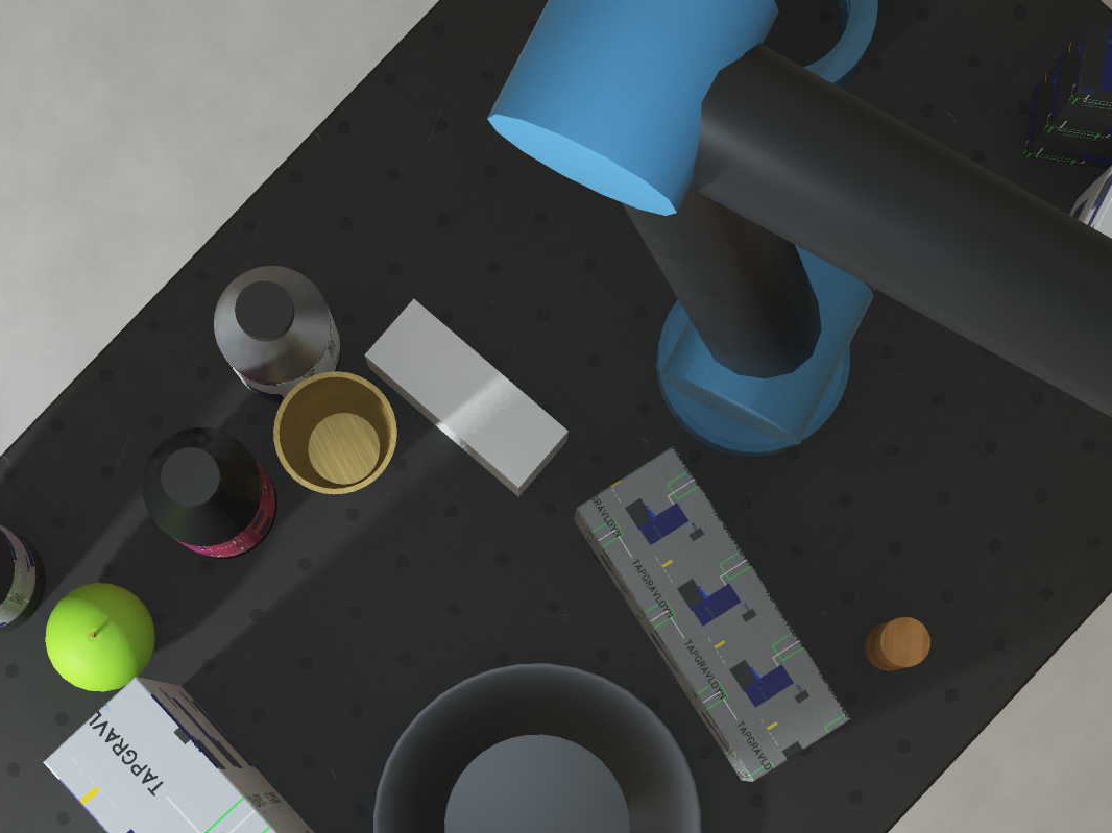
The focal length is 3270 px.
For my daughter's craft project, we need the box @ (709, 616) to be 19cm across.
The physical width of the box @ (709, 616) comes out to 7cm.
